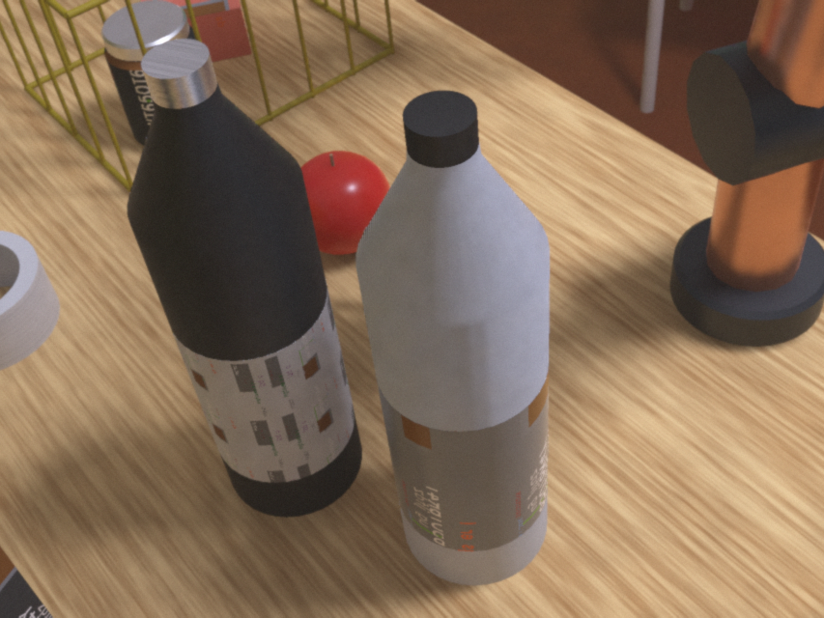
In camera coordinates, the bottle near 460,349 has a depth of 18 inches.
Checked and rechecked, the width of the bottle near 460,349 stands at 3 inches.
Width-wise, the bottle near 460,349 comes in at 3 inches.
